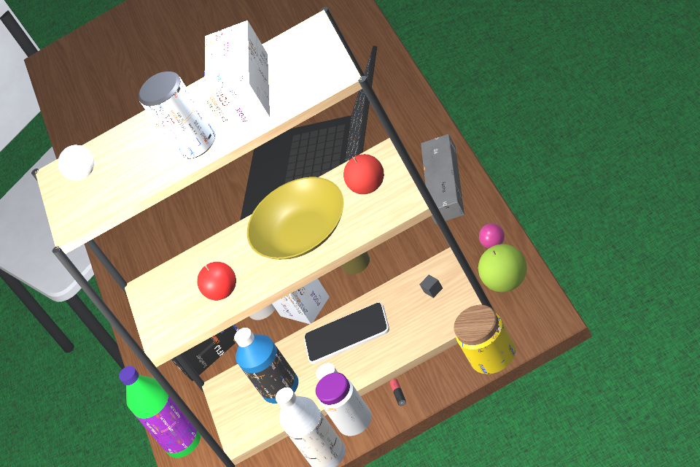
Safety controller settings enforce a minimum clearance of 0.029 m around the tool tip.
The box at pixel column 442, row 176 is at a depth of 3 m.
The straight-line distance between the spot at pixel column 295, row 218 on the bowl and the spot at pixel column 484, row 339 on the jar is 0.4 m.
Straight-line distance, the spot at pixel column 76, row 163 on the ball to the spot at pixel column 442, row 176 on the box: 0.8 m.
